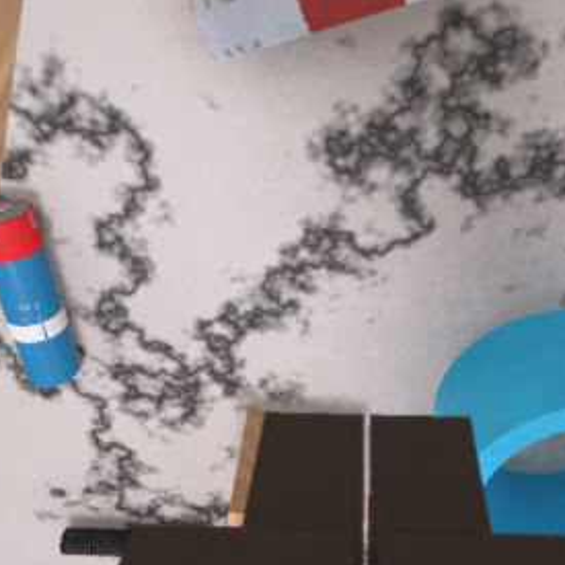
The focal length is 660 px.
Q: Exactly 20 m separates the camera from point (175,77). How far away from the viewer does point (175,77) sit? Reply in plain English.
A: That 20 m doesn't fit this picture. I'd estimate 20 centimetres.
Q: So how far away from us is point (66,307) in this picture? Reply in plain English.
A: 24 centimetres, roughly.
